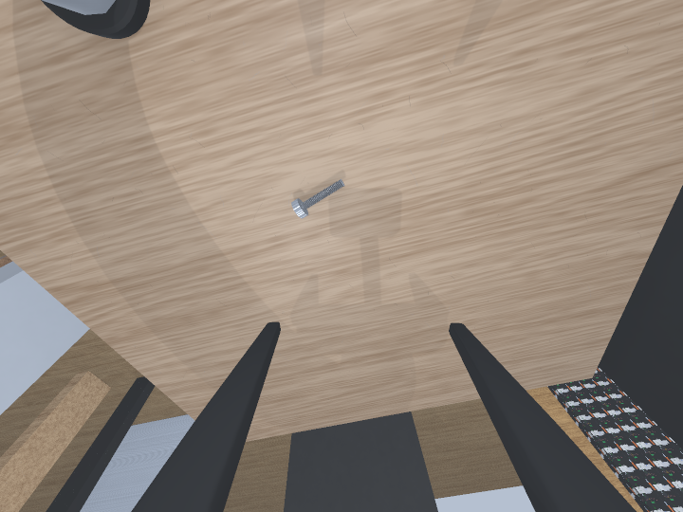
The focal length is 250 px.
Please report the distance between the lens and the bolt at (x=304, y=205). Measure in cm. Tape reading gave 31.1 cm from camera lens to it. 31.1
